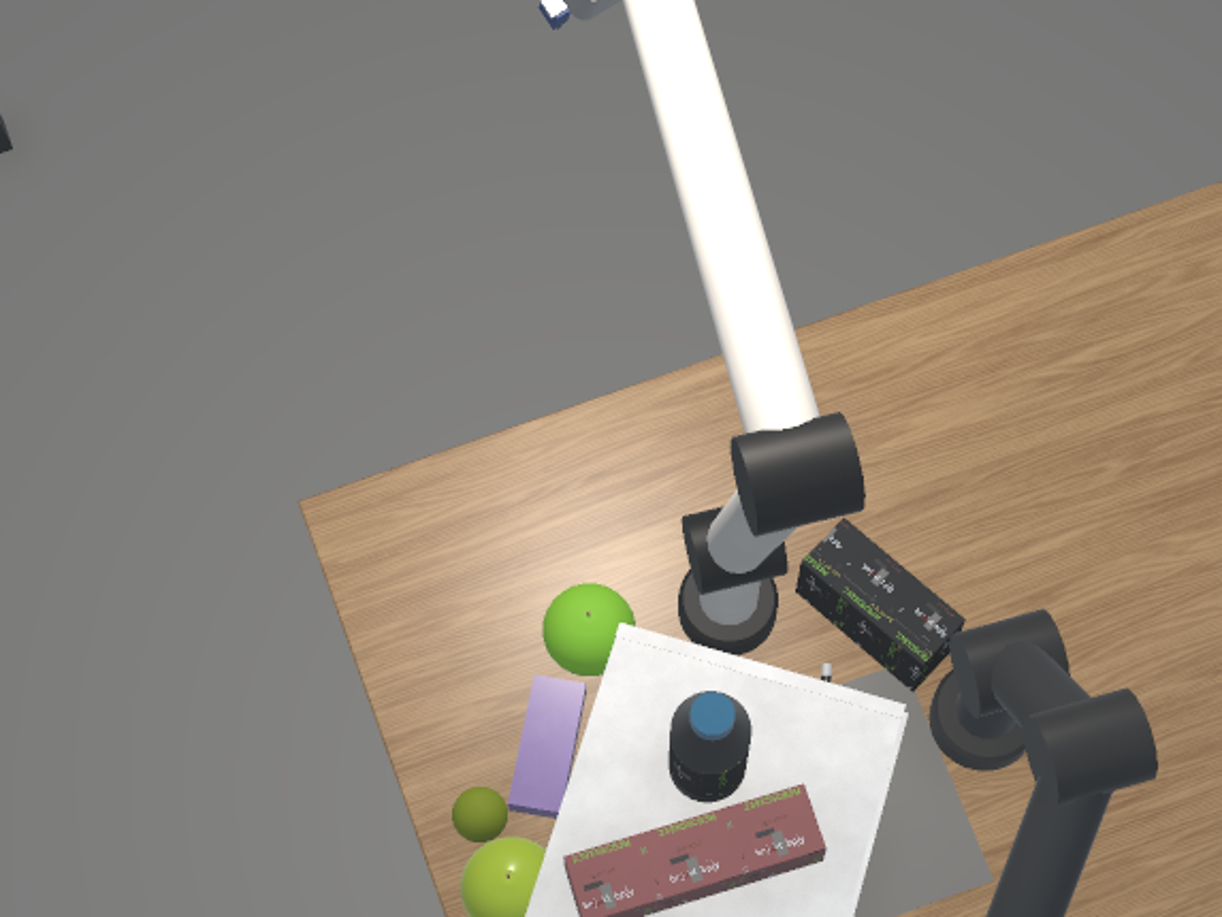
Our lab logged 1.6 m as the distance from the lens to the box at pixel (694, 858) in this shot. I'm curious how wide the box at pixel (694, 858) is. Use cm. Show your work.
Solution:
Depth ~ 160.0 cm (given)
Edge pixels: (684, 822), (707, 897)
Apparent size = sqrt((707 - 684)**2 + (897 - 822)**2) = 78 px
Focal length ~ 2300 px
Actual size = depth * apparent size / focal length = 160.0 * 78 / 2300 = 5.4 cm
